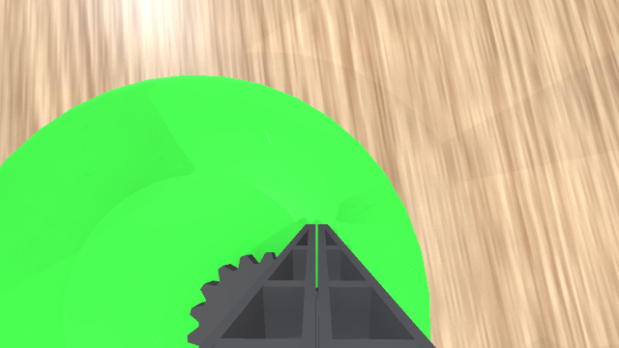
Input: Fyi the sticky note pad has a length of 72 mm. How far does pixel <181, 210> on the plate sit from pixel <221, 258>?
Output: Approximately 28 mm
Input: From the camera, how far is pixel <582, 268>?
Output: Approximately 159 mm
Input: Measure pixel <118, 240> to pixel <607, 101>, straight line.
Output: Approximately 235 mm
